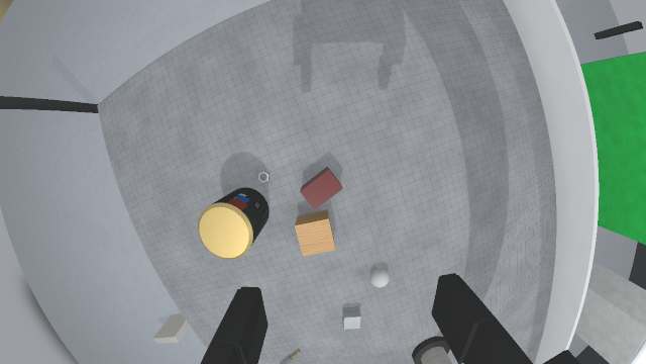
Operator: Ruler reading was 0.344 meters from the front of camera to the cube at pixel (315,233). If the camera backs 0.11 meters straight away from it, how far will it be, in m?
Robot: 0.454
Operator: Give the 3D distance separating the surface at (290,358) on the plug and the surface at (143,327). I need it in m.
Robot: 2.02
